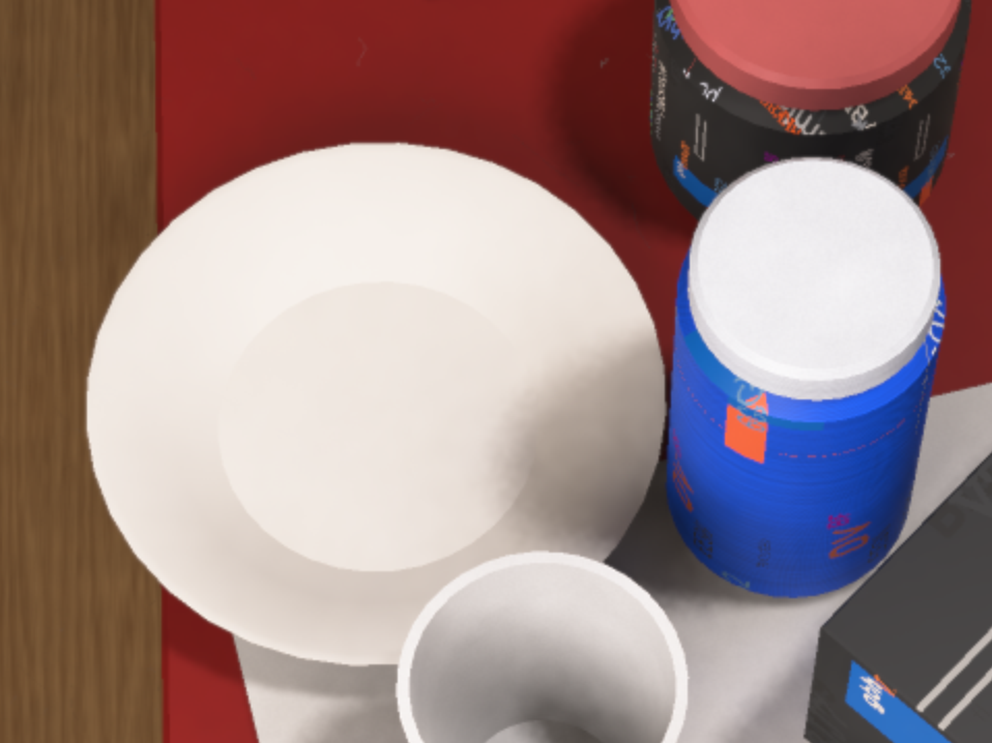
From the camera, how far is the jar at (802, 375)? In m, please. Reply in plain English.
Looks like 0.998m.
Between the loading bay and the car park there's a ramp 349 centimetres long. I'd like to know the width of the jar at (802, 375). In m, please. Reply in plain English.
0.064m, roughly.
